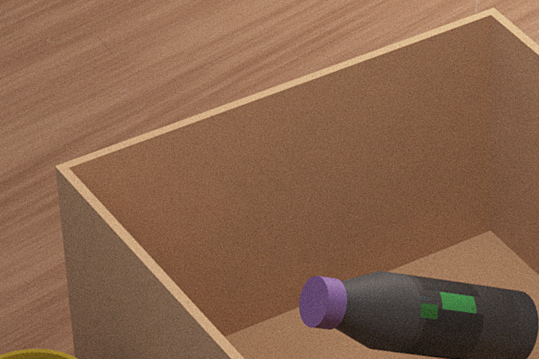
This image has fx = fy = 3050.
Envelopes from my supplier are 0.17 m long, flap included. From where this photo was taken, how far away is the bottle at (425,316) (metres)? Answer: Approximately 1.79 m.
